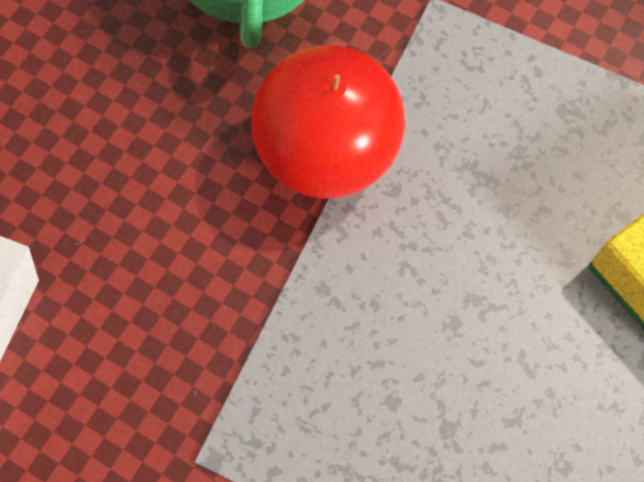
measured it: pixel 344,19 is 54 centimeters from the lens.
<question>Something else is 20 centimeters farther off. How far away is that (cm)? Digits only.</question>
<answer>74</answer>
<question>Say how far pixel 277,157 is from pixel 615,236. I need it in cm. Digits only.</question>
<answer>12.7</answer>
